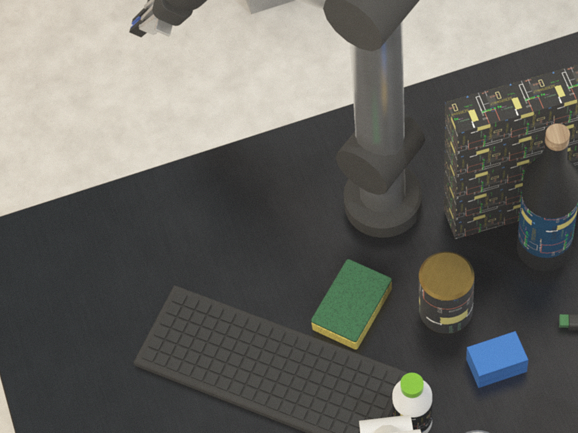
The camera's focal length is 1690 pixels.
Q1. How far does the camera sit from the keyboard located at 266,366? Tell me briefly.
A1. Around 2.31 meters.

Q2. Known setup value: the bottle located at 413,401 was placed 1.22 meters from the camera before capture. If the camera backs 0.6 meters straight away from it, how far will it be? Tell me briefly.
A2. That would be 1.82 meters.

